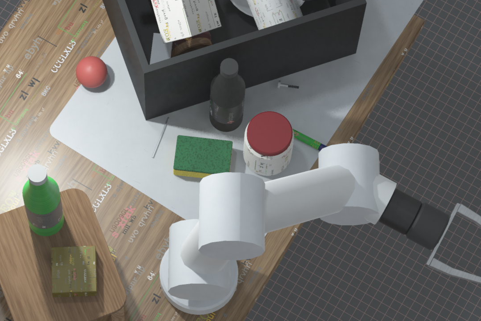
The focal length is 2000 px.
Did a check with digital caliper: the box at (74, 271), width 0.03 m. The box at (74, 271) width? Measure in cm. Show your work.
Real size = 3.0 cm (given)
So the width is 3.0 cm.
